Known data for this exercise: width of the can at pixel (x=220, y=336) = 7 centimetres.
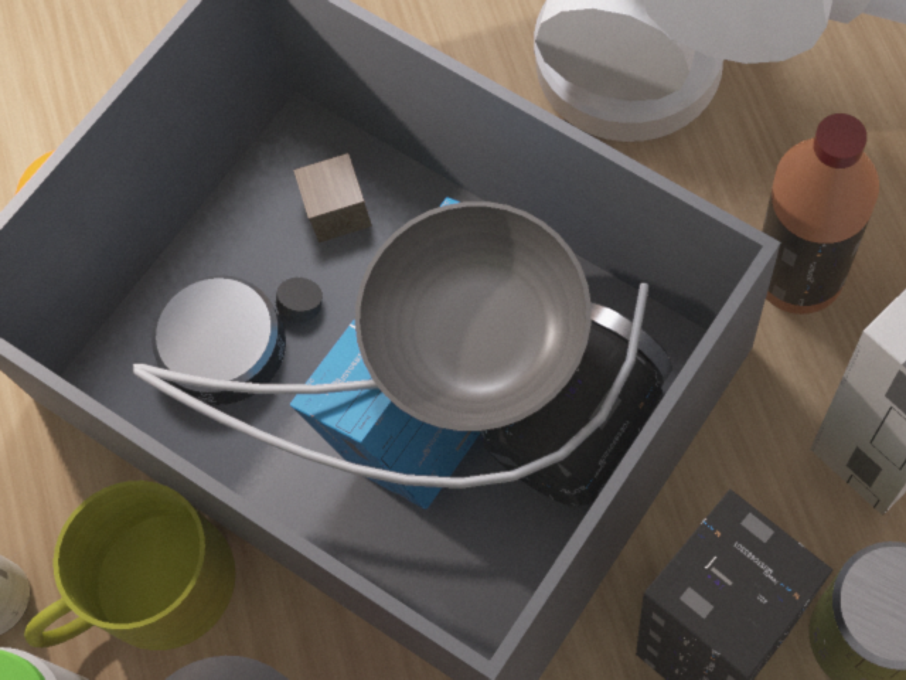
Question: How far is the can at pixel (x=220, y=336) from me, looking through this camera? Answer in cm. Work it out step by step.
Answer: Physical size ≈ 7.0 cm, as given
Endpoints: (156, 318), (285, 336)
Size in pixels = √((285 − 156)² + (336 − 318)²) = 130 px
Focal length ≈ 1420 px
Depth = focal length × physical size ÷ size in pixels = 1420 × 7.0 ÷ 130 = 76.5 cm
